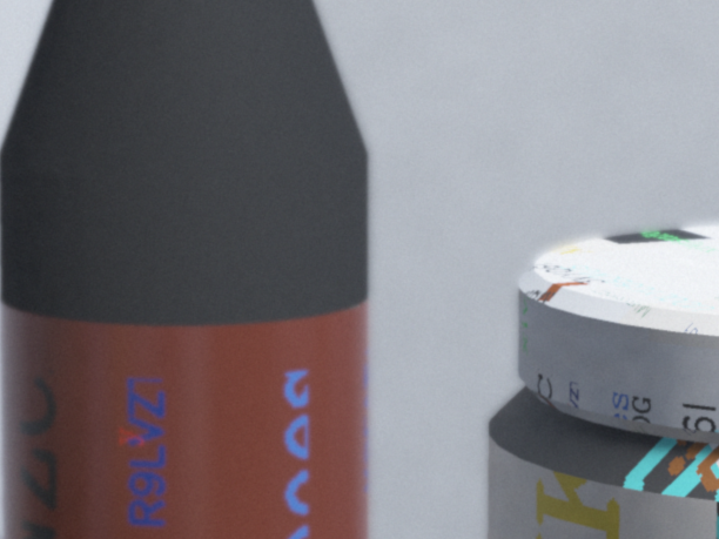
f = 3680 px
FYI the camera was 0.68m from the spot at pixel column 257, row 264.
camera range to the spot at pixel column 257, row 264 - 0.68m.
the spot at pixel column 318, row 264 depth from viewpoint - 0.69m.
